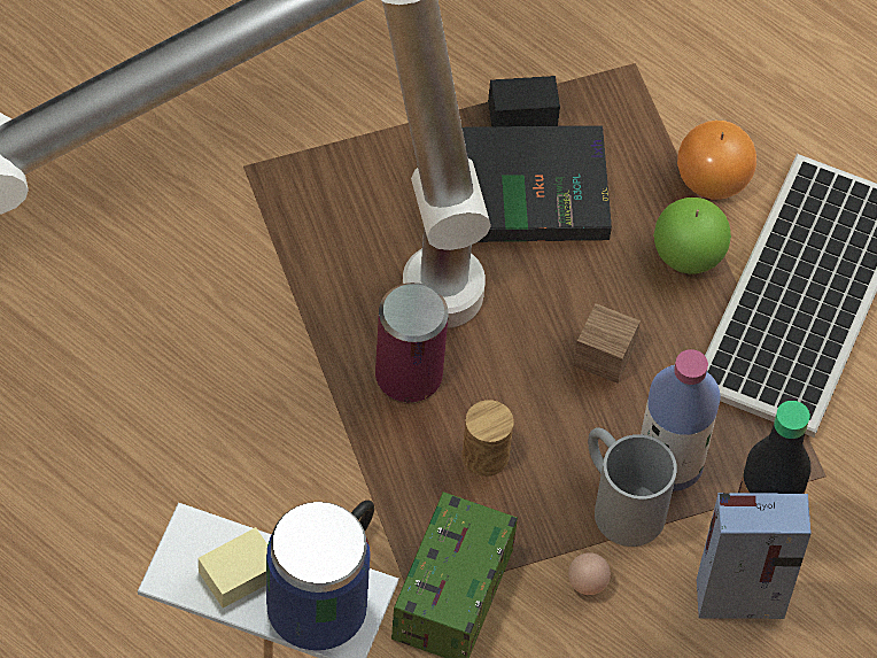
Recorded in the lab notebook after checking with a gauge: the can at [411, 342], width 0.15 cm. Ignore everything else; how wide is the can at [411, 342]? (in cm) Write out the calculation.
0.15 cm can't be right, so I'll go by the picture.
Distance from the camera ≈ 309.8 cm
Edges: (377, 339), (445, 345)
Size in pixels = √((445 − 377)² + (345 − 339)²) = 68 px
Focal length ≈ 3270 px
Physical size = distance from the camera × size in pixels ÷ focal length = 309.8 × 68 ÷ 3270 = 6.4 cm
